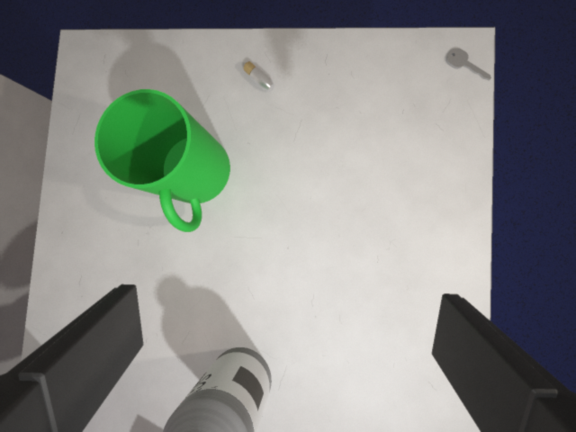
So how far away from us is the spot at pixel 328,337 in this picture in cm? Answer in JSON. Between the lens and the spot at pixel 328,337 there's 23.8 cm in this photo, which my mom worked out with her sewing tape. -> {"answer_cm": 23.8}
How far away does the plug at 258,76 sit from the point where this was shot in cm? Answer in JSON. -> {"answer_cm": 24.8}
